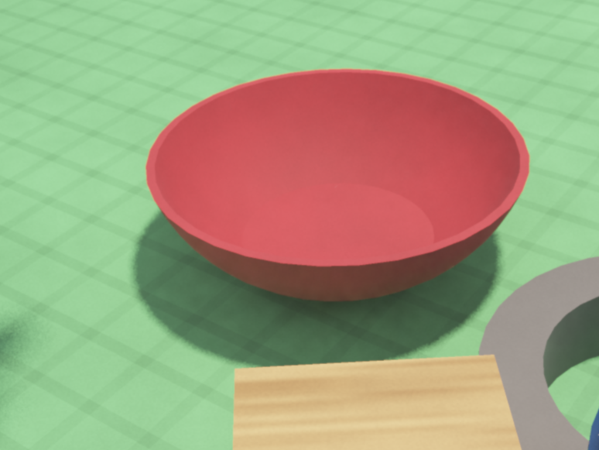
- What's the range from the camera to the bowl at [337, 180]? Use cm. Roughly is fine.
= 38
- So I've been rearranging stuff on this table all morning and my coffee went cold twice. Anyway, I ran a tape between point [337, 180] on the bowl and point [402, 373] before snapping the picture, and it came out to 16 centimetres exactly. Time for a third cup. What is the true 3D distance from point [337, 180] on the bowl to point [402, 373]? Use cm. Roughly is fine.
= 16
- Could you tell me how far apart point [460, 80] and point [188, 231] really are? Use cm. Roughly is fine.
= 20
